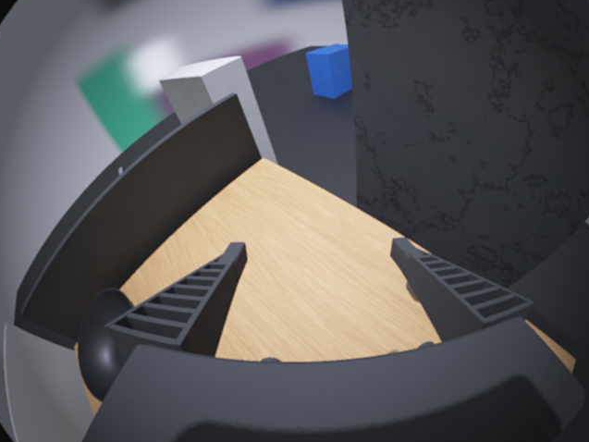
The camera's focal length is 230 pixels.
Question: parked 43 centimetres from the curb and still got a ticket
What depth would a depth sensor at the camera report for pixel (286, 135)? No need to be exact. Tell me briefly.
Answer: Approximately 195 centimetres.

